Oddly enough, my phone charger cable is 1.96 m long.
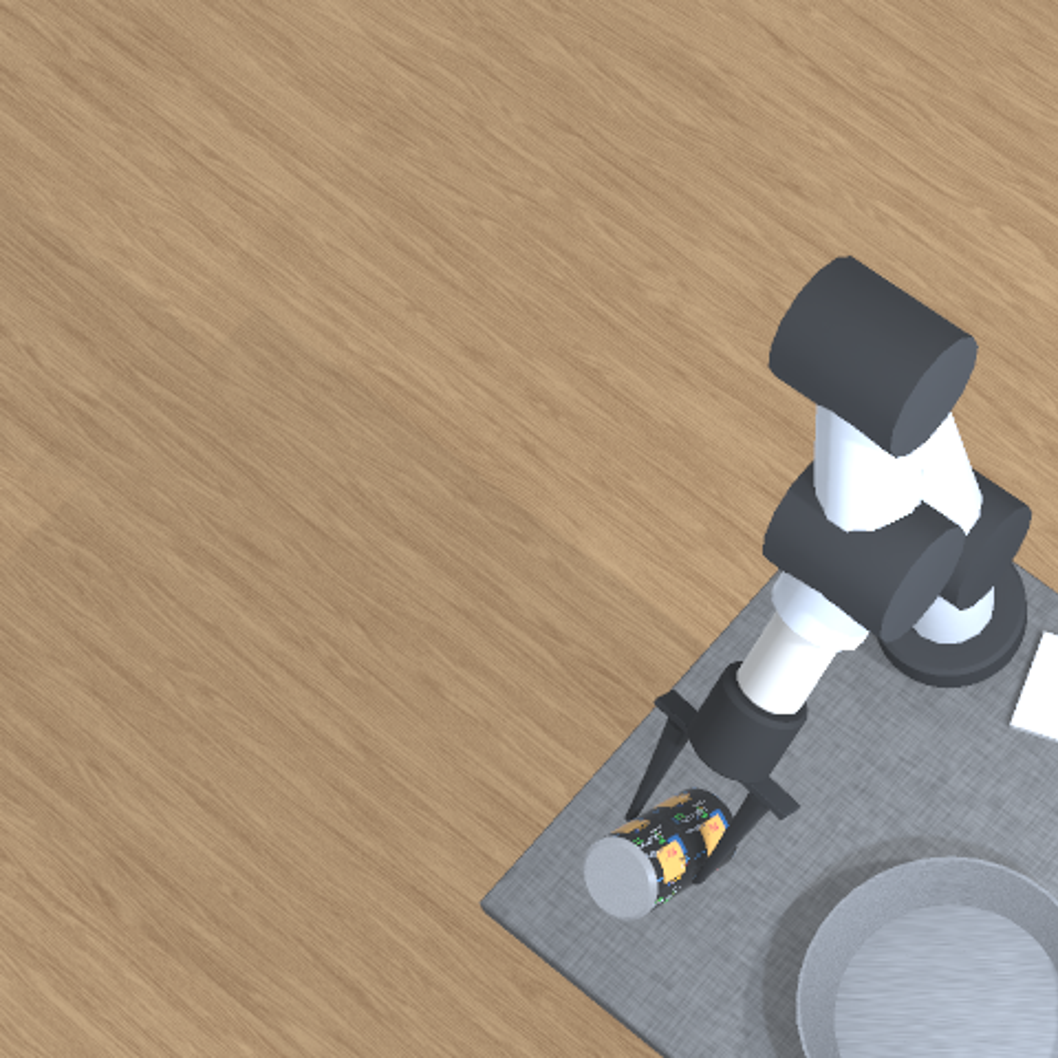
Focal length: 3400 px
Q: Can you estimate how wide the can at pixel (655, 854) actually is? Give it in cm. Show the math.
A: Depth ≈ 253.3 cm
Endpoints: (639, 815), (682, 890)
Apparent span = √((682 - 639)² + (890 - 815)²) = 86 px
Actual span = depth × apparent span / focal length = 253.3 × 86 / 3400 = 6.4 cm
